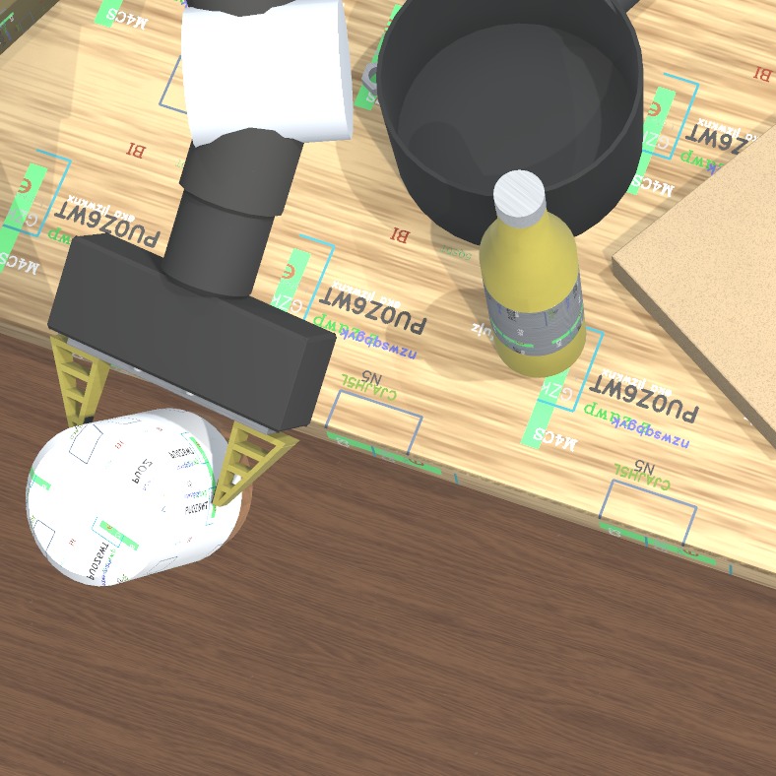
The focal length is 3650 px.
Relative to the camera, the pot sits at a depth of 241 centimeters.
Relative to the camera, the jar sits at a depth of 193 centimeters.
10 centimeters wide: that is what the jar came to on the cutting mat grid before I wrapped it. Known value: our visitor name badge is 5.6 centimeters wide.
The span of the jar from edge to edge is 10 centimeters.
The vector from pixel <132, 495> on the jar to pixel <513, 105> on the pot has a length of 53 centimeters.
